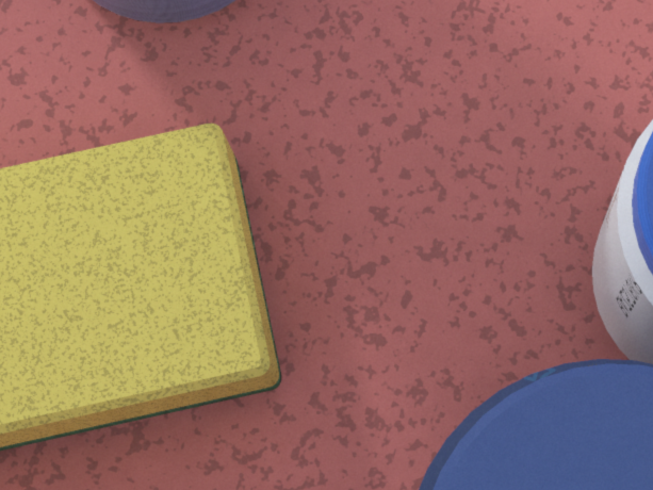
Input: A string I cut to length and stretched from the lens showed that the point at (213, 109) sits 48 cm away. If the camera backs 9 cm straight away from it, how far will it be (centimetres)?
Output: 57 cm
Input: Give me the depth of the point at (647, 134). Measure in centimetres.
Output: 39 cm
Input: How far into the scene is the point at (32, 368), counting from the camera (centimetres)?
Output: 44 cm
